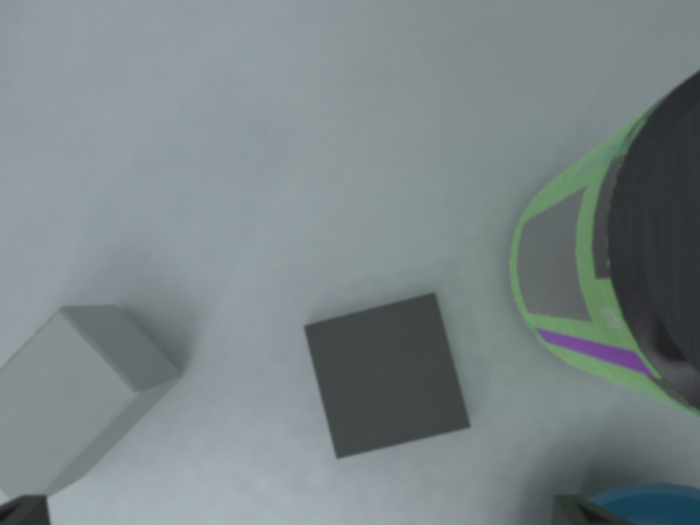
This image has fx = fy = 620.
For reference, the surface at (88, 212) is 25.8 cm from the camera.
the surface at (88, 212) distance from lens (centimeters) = 25.8
